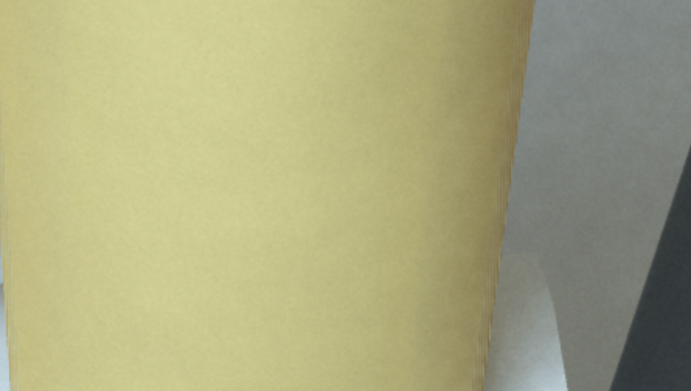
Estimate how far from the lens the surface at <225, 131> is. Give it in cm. 57.7 cm.
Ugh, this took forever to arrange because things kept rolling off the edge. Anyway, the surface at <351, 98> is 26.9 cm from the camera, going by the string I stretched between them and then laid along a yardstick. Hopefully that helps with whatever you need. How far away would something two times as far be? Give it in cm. 53.8 cm.
